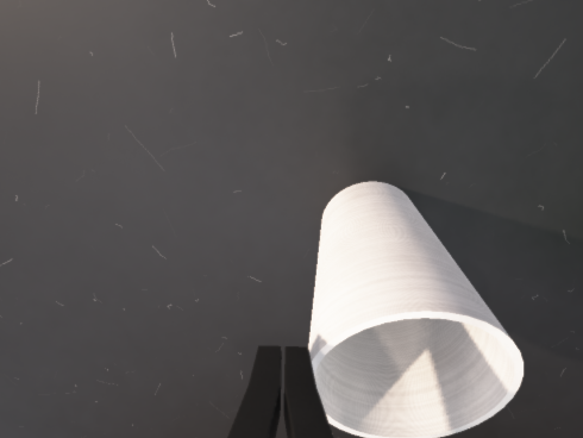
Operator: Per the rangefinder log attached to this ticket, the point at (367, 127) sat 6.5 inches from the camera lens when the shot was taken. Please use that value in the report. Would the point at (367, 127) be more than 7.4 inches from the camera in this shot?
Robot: Nope
